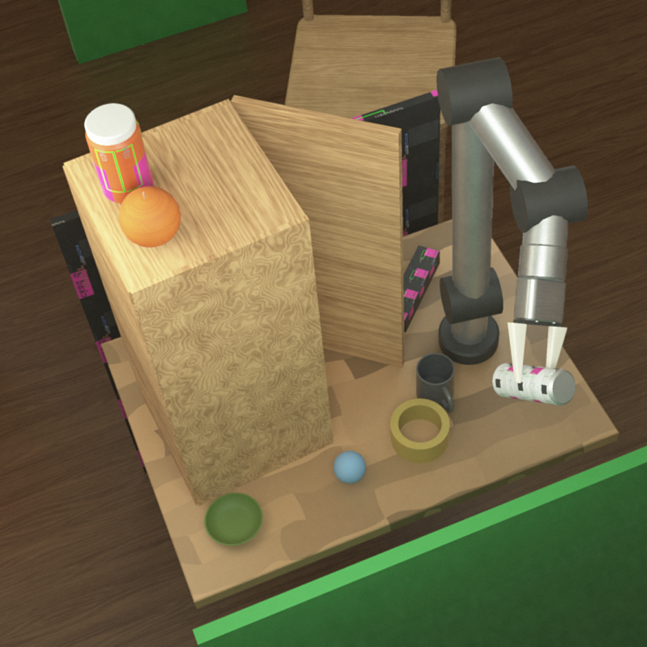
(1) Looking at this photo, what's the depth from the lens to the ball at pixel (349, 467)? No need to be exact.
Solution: 2 m
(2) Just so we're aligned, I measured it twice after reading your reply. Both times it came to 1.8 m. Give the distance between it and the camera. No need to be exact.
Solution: 1.8 m
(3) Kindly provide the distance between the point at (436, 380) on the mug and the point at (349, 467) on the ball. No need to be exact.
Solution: 0.2 m
